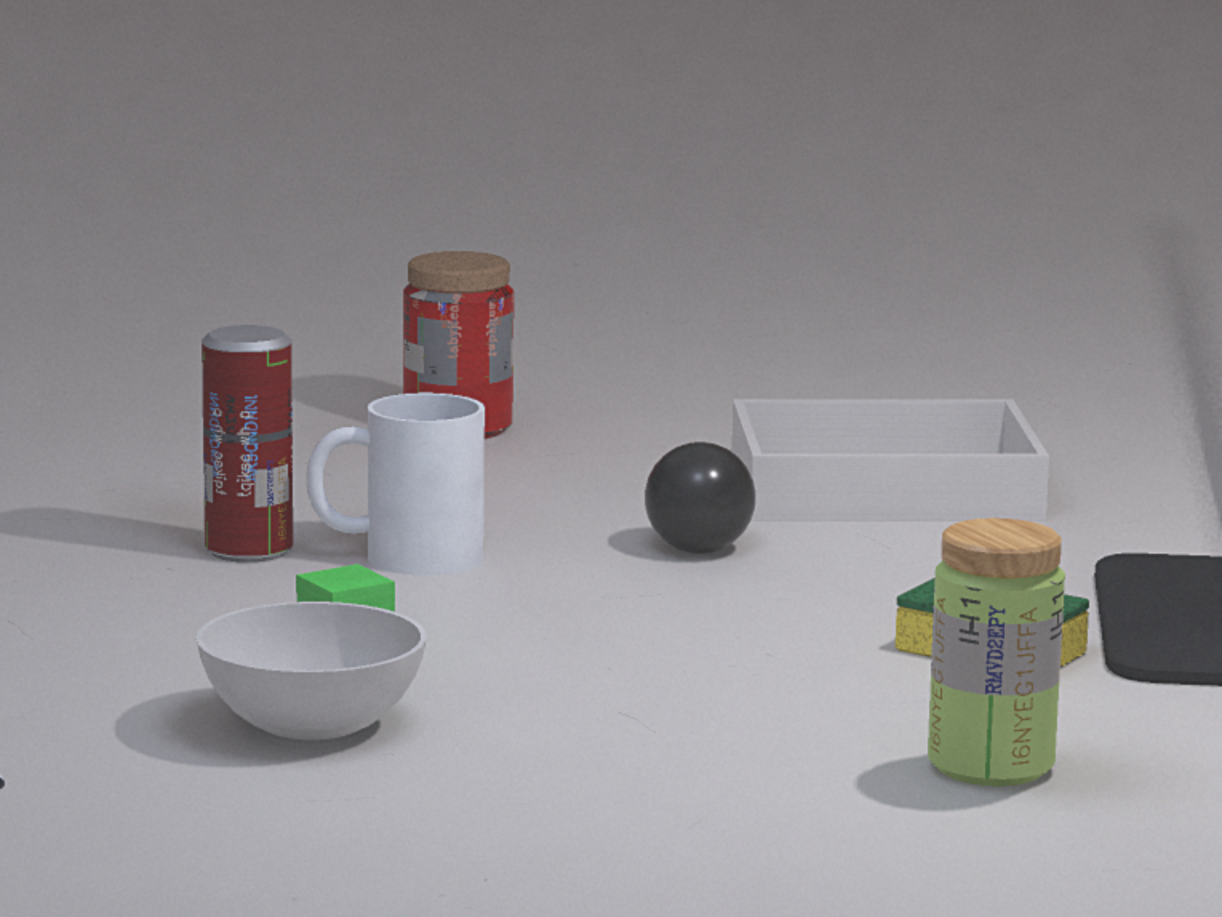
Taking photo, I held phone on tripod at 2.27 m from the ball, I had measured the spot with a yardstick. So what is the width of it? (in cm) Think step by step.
Distance ≈ 227.0 cm (from the question)
Opposite edges: (660, 536), (737, 459)
Size in pixels = √((737 − 660)² + (536 − 459)²) = 109 px
Focal length ≈ 3830 px
Actual size = distance × size in pixels / focal length = 227.0 × 109 / 3830 = 6.5 cm
